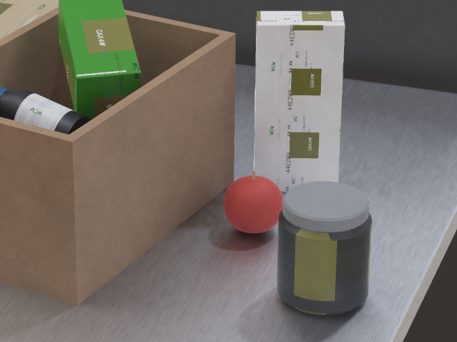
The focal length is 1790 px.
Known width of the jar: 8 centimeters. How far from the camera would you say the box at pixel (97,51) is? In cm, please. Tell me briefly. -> The camera is 169 centimeters from the box at pixel (97,51).
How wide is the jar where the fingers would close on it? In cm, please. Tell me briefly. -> I'll go with the given 8 centimeters.
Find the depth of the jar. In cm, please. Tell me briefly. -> 155 centimeters from the camera.
